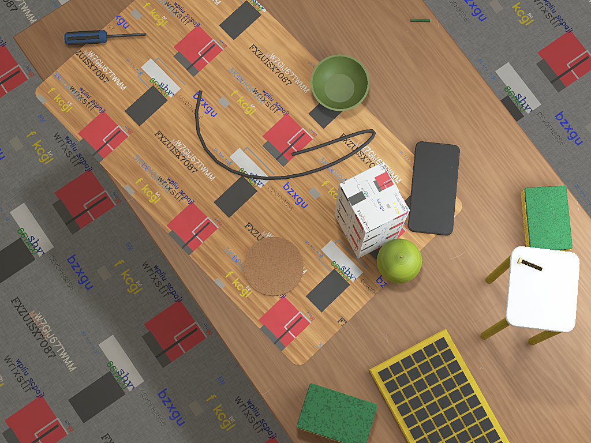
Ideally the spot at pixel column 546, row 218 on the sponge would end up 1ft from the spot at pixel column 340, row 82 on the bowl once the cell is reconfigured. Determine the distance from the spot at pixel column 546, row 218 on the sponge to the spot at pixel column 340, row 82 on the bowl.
1.2ft
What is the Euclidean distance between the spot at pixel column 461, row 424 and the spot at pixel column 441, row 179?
1.2ft
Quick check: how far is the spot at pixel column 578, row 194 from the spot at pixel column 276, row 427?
2.9ft
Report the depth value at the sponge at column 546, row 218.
5.7ft
